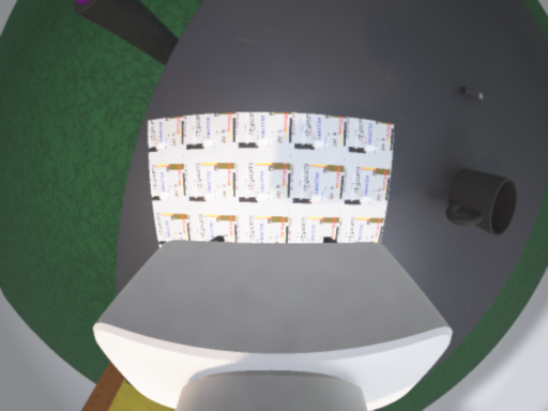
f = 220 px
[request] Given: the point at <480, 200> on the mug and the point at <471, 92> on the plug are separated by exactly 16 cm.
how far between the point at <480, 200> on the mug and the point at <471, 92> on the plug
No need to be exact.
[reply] 16 cm
